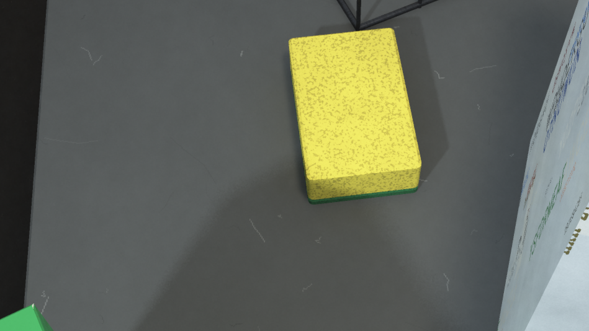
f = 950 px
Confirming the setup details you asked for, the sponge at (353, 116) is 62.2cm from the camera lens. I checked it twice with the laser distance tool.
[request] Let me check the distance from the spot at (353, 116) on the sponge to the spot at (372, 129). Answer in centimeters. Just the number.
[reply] 1.5
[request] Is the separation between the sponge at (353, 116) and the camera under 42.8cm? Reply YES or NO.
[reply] NO
